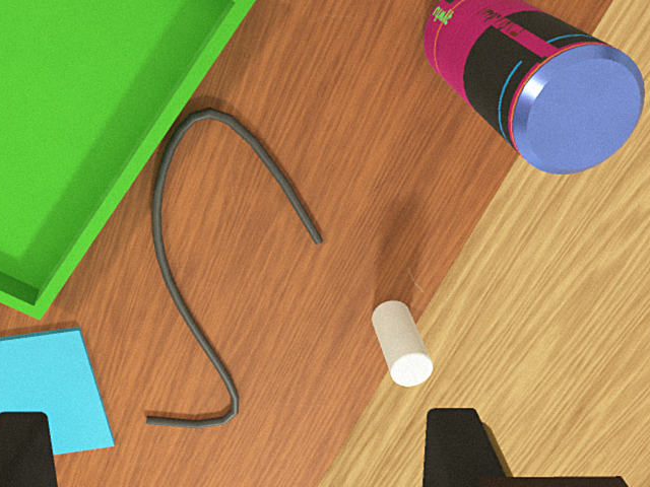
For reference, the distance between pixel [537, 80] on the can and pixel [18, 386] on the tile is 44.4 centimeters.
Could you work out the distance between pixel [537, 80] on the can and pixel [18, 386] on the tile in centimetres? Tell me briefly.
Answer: Straight line: 44.4 centimeters.
